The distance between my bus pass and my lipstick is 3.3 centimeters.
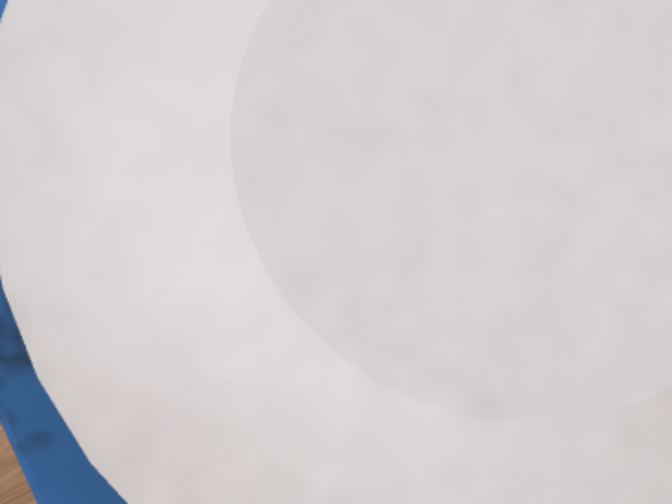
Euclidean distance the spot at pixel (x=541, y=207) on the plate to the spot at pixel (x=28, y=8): 10.8 centimeters.
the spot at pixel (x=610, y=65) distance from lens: 20.1 centimeters.
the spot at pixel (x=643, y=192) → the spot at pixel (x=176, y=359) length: 9.6 centimeters.
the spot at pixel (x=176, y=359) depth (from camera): 18.3 centimeters.
